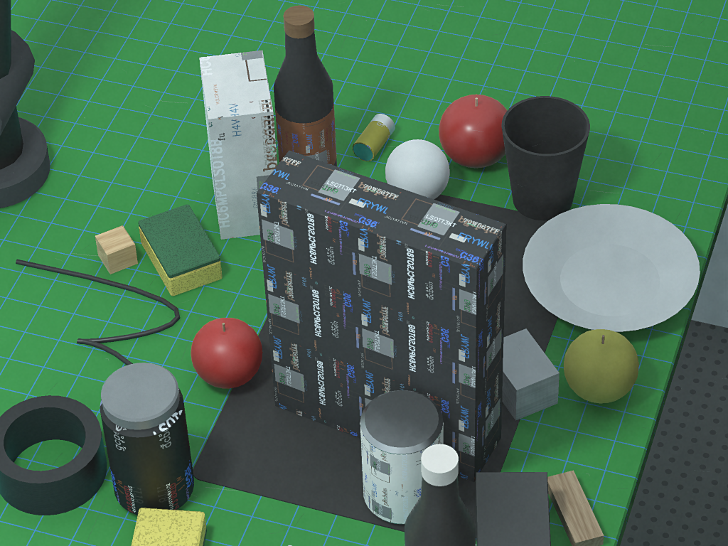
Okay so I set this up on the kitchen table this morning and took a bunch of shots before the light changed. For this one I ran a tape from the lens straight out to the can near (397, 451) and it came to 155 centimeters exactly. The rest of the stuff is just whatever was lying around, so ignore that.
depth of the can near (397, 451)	155 centimeters
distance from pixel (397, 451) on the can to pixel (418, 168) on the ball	32 centimeters
